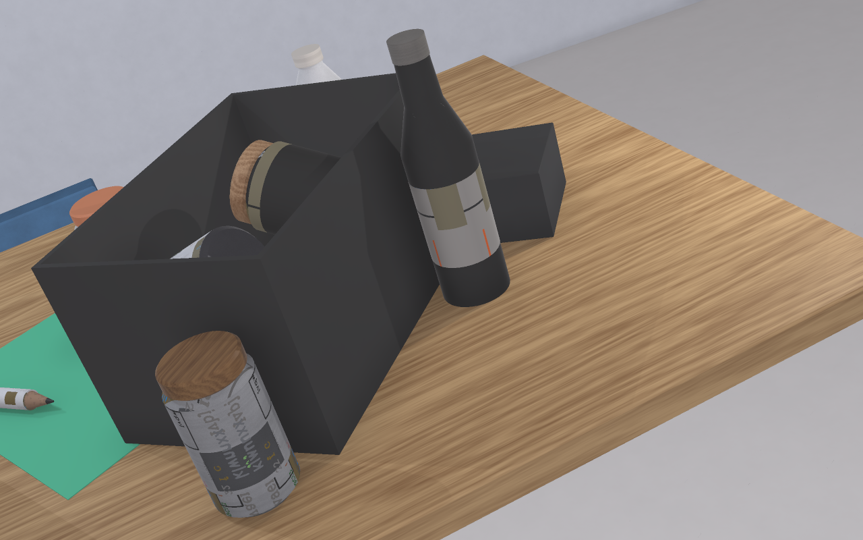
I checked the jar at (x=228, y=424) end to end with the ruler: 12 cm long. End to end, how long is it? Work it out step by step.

Physical size = 12.0 cm, as given
So the length is 12.0 cm.
